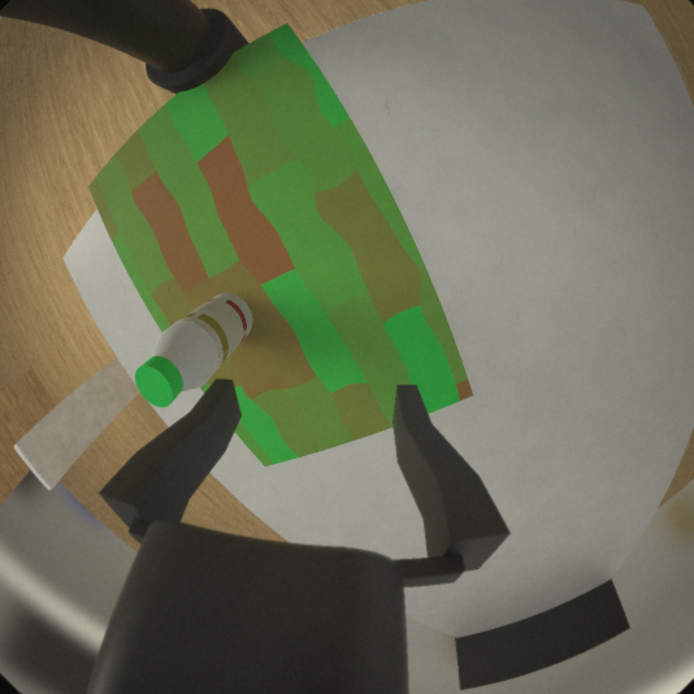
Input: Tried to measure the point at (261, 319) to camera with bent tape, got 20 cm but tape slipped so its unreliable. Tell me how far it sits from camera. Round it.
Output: about 26 cm
